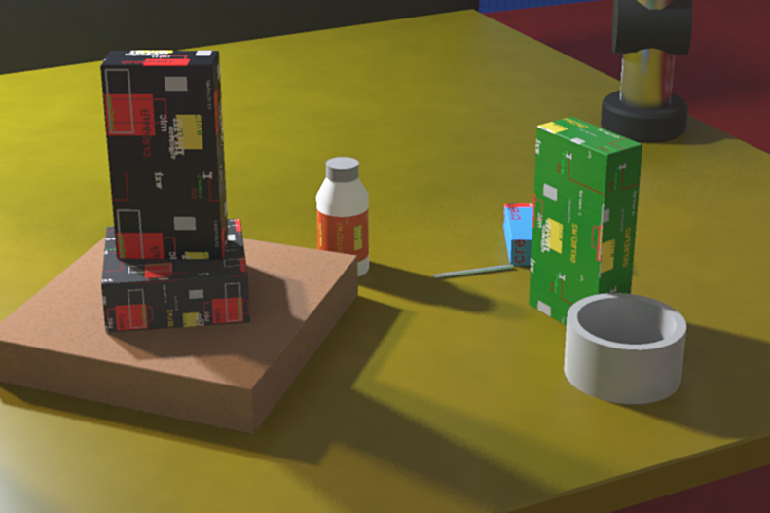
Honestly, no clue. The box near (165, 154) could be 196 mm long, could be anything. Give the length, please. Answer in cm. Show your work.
Distance from the camera ≈ 104.6 cm
Endpoints: (159, 50), (169, 258)
Apparent span = √((169 - 159)² + (258 - 50)²) = 208 px
Focal length ≈ 1310 px
Physical span = distance from the camera × apparent span / focal length = 104.6 × 208 / 1310 = 16.6 cm
